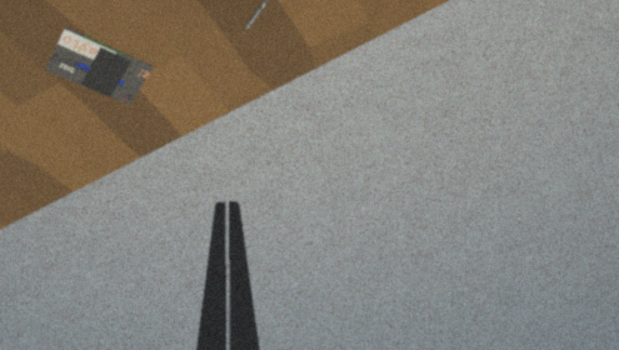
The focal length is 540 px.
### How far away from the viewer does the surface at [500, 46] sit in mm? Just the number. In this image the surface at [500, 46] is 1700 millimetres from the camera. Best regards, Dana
1700

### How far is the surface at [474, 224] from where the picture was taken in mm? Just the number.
2368

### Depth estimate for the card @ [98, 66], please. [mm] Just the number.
484

